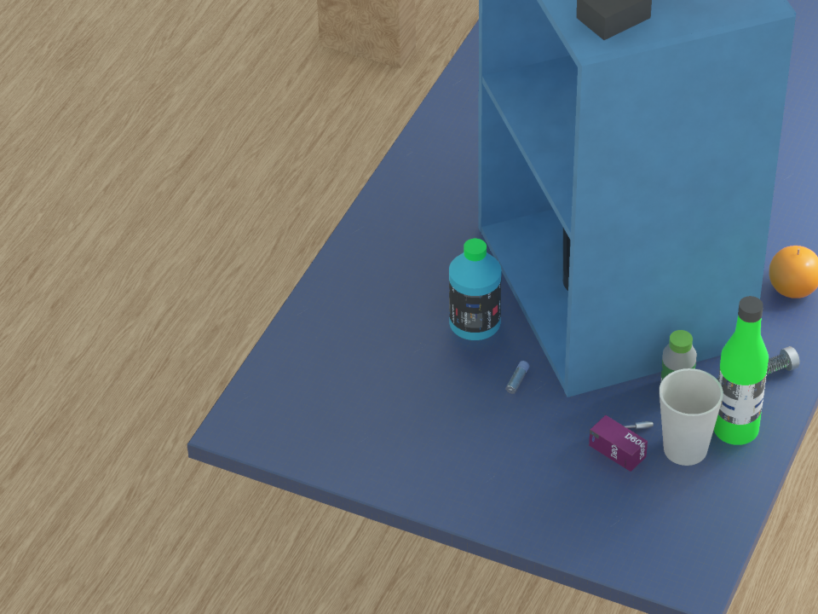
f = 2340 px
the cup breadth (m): 0.07
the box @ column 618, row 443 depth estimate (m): 3
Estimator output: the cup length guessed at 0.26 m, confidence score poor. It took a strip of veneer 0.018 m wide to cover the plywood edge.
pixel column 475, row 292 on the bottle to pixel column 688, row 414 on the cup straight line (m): 0.35
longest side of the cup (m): 0.12
